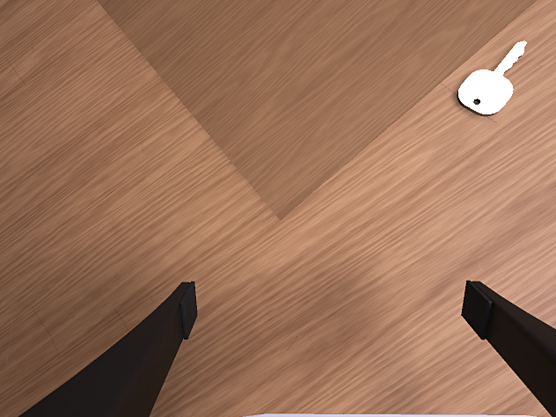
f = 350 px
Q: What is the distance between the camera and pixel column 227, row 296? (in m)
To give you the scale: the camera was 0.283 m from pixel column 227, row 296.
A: 0.283 m
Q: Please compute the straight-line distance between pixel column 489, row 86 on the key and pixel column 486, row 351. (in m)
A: approx. 0.193 m
